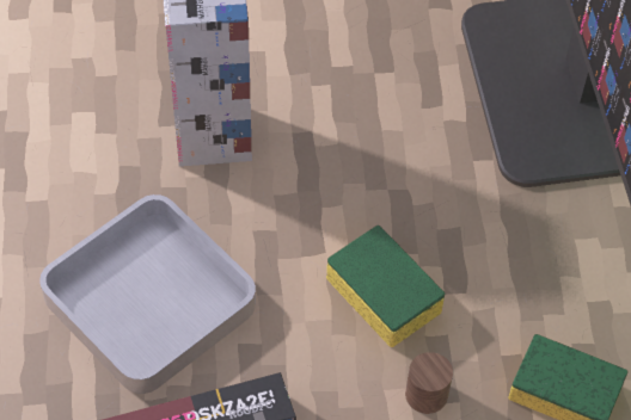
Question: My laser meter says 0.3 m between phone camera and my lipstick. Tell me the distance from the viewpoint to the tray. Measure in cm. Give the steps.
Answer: Actual size ≈ 14.9 cm
Opposite edges: (82, 342), (213, 241)
Size in pixels = √((213 − 82)² + (342 − 241)²) = 165 px
Focal length ≈ 1540 px
Depth = focal length × actual size ÷ size in pixels = 1540 × 14.9 ÷ 165 = 139.1 cm
